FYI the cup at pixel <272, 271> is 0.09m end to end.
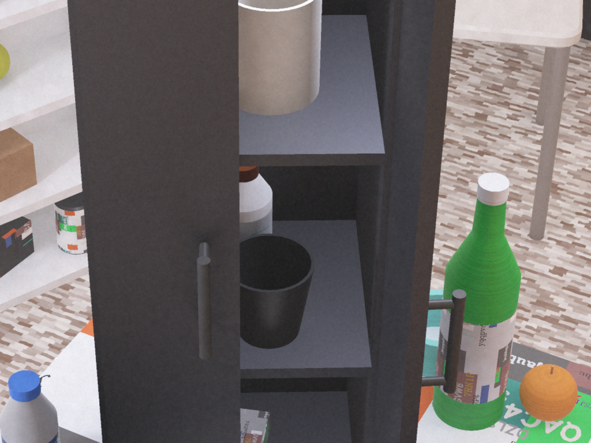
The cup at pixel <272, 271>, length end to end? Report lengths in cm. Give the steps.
Physical size = 9.0 cm (your figure)
Answer: 9.0 cm
